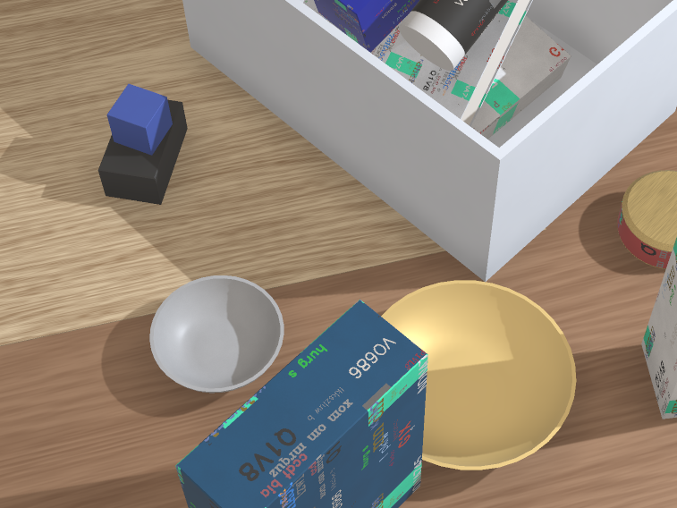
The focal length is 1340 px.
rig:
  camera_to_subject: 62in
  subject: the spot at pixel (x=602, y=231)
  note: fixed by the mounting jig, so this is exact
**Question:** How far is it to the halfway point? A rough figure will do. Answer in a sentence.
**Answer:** That comes to 31in.

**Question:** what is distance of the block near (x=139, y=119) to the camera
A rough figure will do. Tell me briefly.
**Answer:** 61in from the camera.

